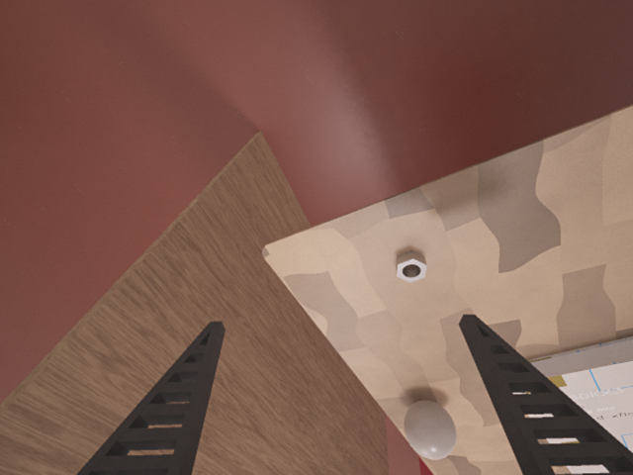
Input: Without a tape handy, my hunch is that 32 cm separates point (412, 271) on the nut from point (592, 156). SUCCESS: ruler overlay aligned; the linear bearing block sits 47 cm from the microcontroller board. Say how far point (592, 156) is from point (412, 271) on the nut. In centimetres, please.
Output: 9.7 cm
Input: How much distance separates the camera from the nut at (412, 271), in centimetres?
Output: 17.8 cm
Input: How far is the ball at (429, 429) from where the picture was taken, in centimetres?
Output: 23.8 cm
